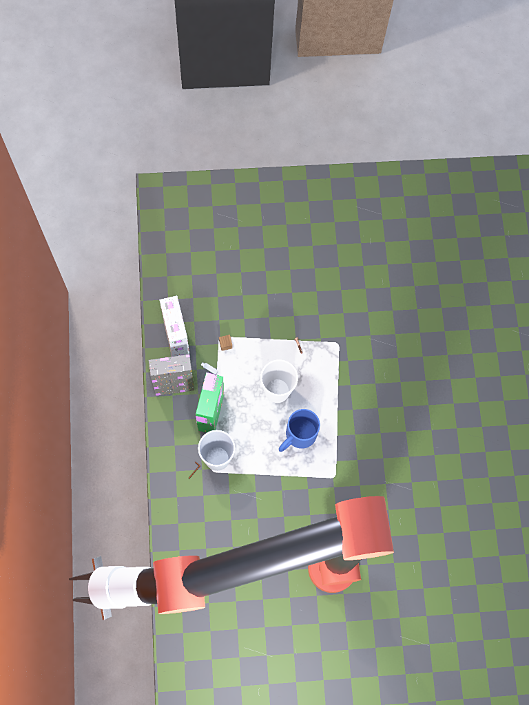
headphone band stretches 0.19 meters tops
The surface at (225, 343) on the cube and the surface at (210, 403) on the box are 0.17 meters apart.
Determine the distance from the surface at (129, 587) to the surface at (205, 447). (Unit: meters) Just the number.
0.41
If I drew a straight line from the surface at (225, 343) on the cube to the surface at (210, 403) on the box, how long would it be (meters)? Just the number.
0.17
